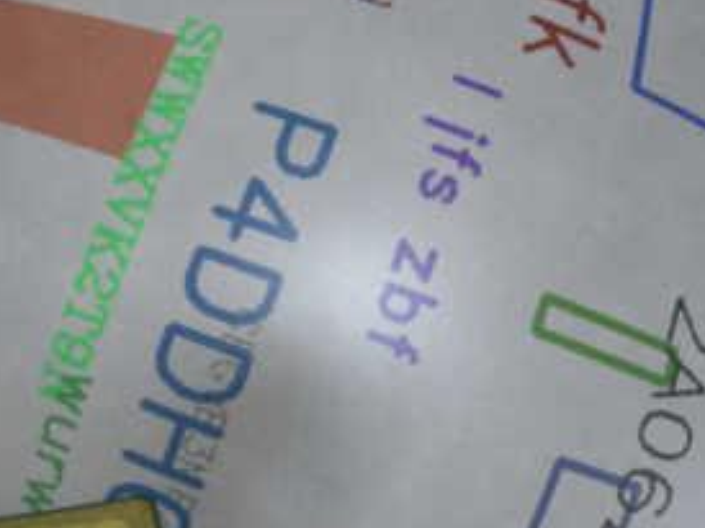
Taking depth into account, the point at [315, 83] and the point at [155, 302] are 8 cm apart.
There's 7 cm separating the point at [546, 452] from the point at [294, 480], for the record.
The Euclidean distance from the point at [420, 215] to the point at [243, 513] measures 9 cm.
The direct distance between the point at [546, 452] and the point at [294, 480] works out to 7 cm.
